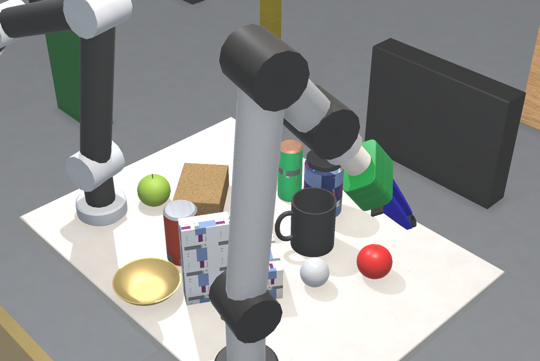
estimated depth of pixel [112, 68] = 1467 millimeters.
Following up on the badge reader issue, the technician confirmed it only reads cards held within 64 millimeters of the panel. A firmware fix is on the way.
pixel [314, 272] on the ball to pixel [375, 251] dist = 125 millimeters.
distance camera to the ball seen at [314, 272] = 1483 millimeters.
